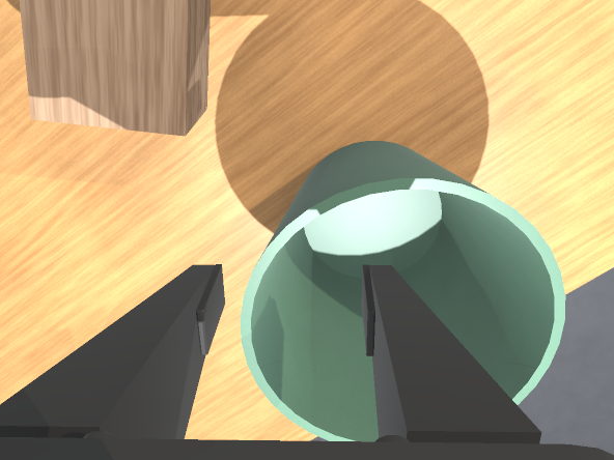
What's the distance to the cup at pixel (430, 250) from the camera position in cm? 23.6cm, roughly.
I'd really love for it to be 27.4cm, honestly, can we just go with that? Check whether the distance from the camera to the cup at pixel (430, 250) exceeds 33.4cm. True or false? False
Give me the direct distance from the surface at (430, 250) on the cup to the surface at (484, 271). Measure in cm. About 4.2cm apart.
